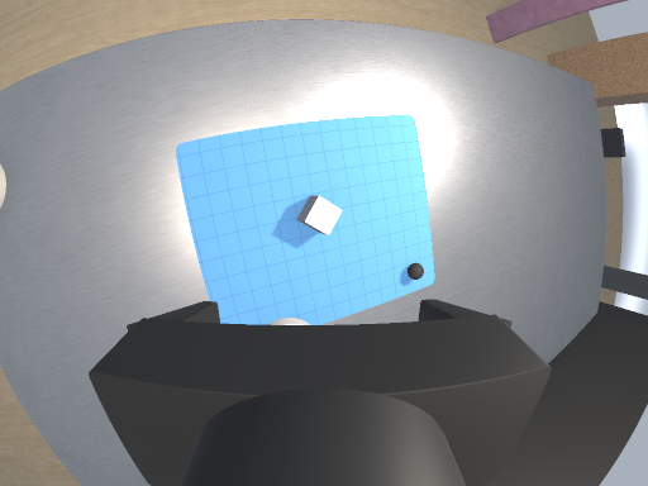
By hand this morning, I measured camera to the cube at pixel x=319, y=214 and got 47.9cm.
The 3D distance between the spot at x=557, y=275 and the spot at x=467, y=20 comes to 195.4cm.
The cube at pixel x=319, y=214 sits 47.9cm from the camera.
